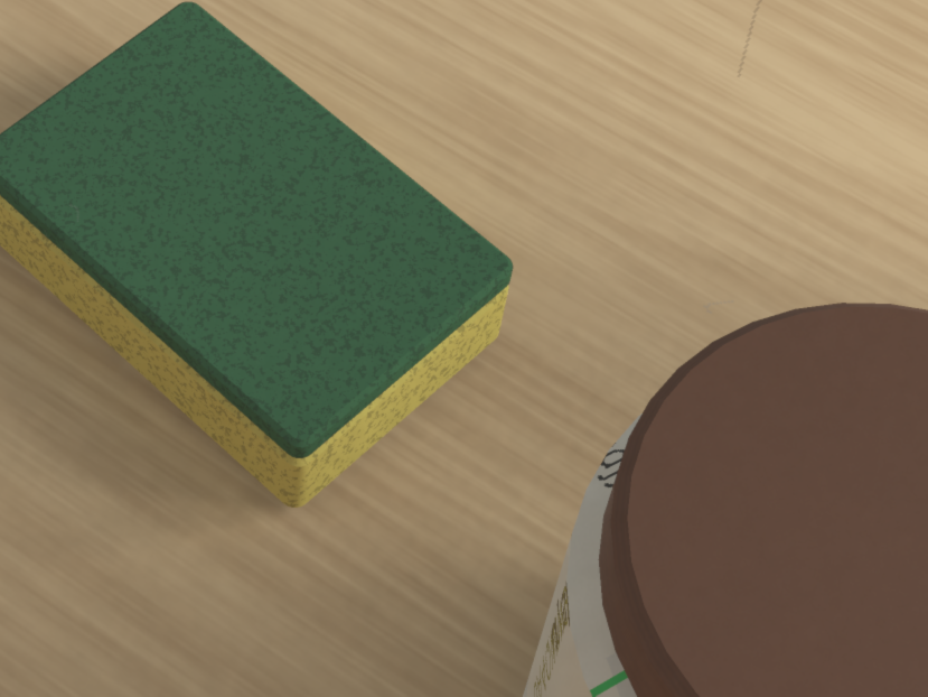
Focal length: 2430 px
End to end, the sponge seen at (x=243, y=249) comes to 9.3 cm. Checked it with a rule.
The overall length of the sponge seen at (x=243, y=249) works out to 9.3 cm.
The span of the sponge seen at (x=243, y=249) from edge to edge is 6.2 cm.
